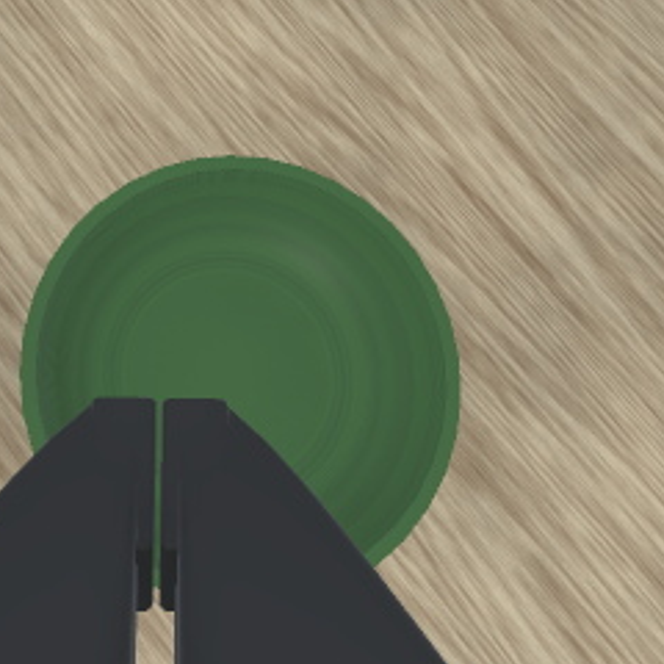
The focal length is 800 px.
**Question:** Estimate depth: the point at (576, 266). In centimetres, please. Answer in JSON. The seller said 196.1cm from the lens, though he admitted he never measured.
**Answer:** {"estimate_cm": 21.2}

